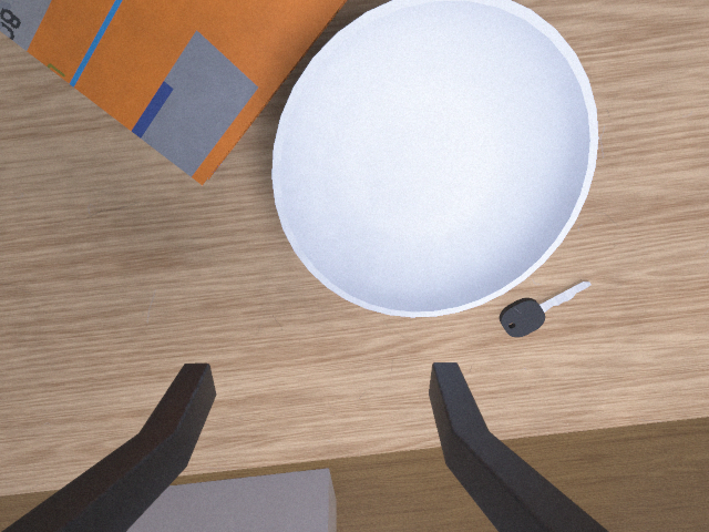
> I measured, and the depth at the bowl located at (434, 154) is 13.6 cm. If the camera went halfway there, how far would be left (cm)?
6.8 cm
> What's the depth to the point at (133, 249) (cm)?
15.2 cm
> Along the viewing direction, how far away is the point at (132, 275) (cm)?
15.7 cm
